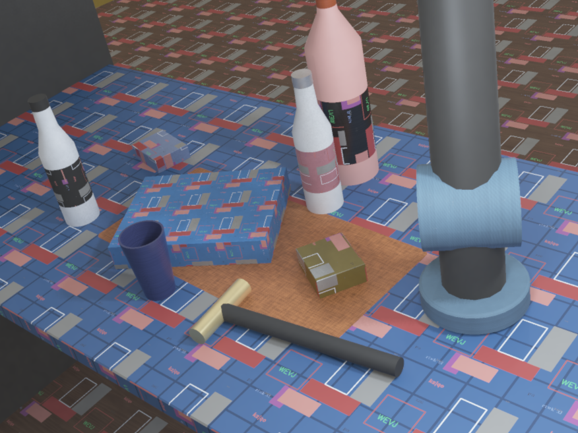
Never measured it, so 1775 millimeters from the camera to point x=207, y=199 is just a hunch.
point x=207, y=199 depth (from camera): 1324 millimeters
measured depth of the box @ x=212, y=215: 1283 millimeters
